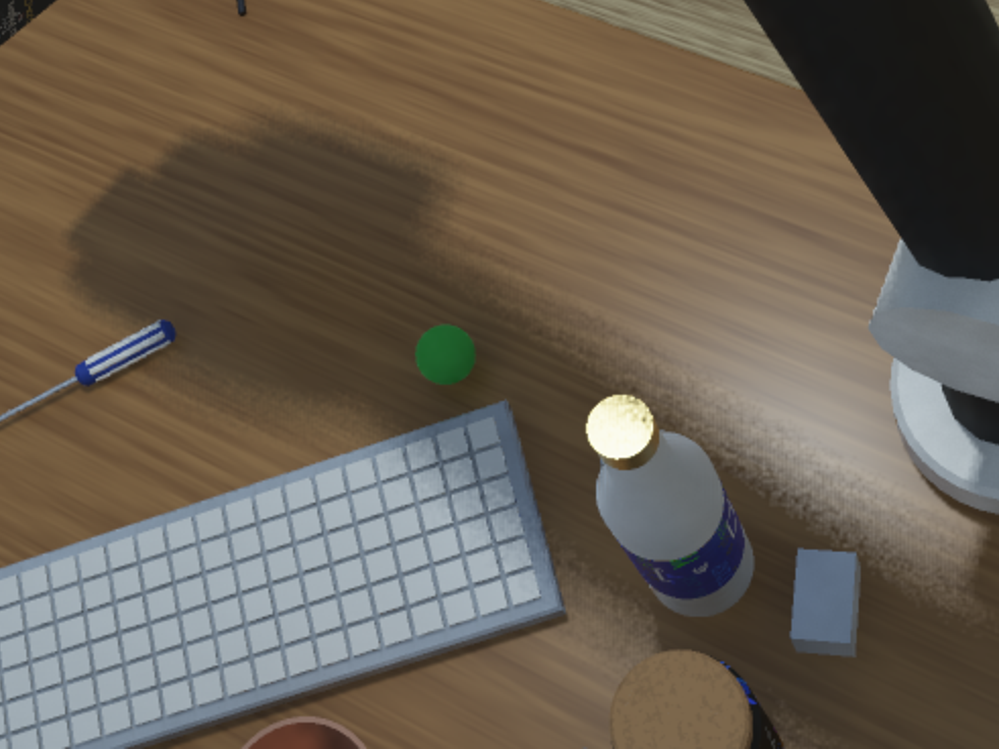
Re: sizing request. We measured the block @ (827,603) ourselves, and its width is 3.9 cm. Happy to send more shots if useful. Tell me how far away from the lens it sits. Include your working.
Real size = 3.9 cm (as stated)
Edges: (795, 600), (858, 604)
Size in the image = √((858 − 795)² + (604 − 600)²) = 63 px
Focal length ≈ 1920 px
Depth = focal length × real size / size in the image = 1920 × 3.9 / 63 = 118.9 cm
